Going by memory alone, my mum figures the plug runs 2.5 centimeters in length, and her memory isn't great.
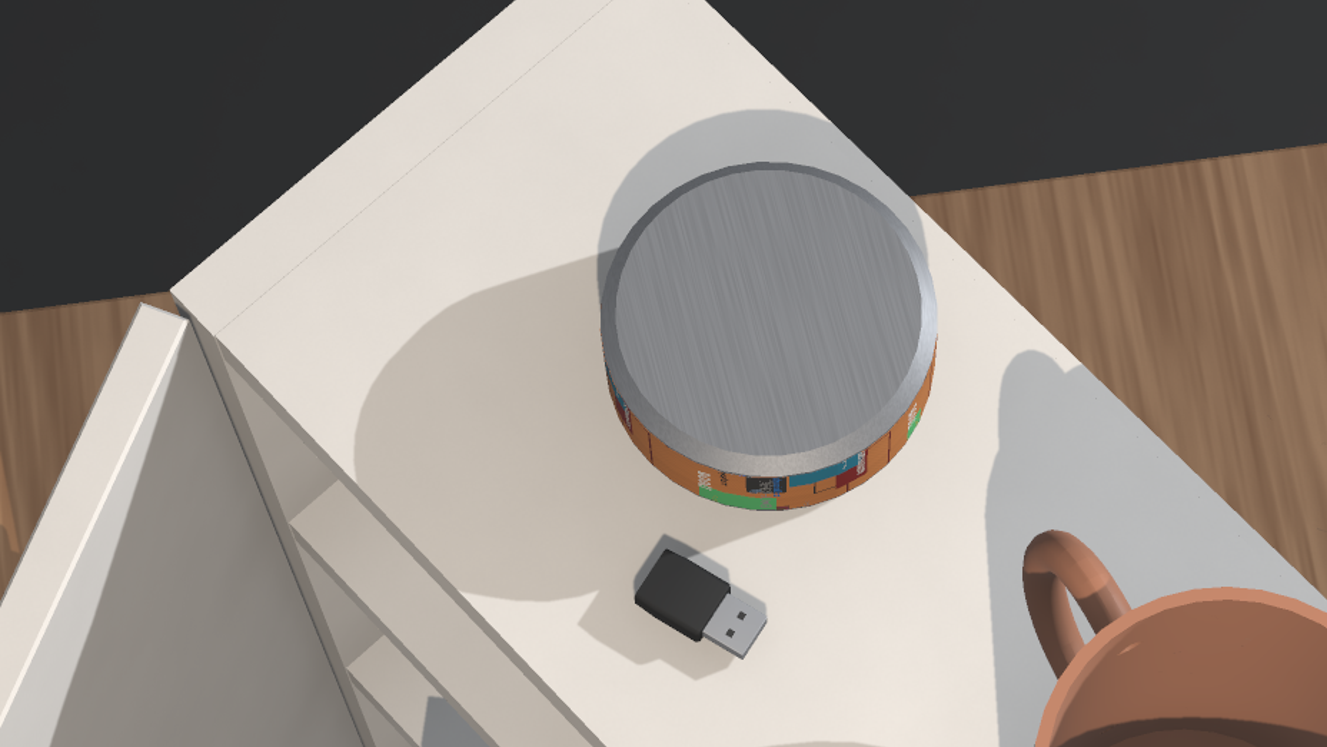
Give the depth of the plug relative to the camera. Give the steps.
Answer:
Physical span ≈ 3.1 cm
Endpoints: (648, 574), (755, 638)
Span in pixels = sqrt((755 - 648)^2 + (638 - 574)^2) = 125 px
Focal length ≈ 3940 px
Depth = focal length * physical span / span in pixels = 3940 * 3.1 / 125 = 97.7 cm
